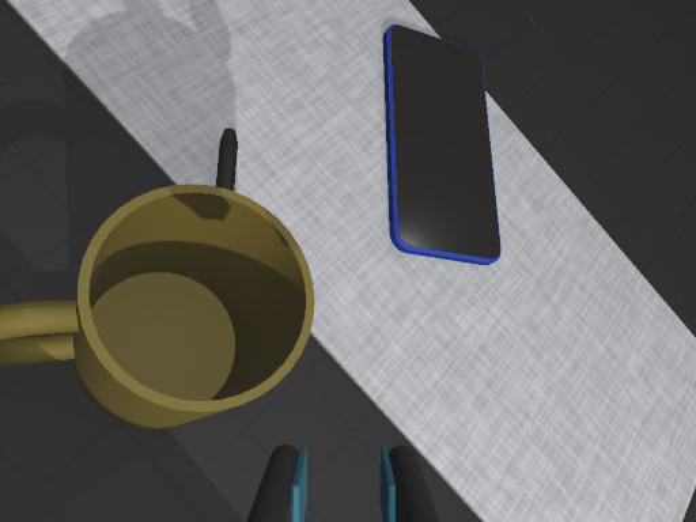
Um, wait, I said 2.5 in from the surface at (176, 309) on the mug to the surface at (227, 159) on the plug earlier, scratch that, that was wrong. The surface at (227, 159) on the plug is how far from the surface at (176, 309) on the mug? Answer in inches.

3.1 in.

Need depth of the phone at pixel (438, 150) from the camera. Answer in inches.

13.8 in.

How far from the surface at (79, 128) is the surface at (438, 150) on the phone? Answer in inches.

7.8 in.

